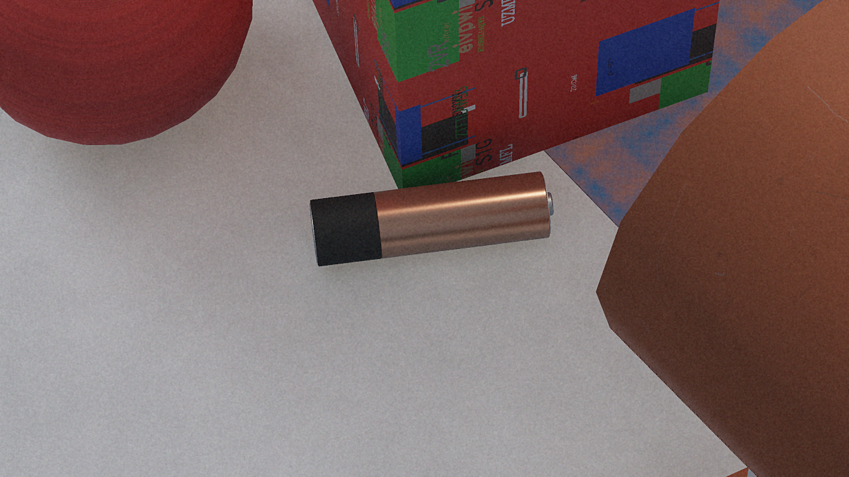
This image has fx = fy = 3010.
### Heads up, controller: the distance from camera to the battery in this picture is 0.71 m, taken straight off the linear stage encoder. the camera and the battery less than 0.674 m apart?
no

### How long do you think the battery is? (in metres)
approximately 0.057 m

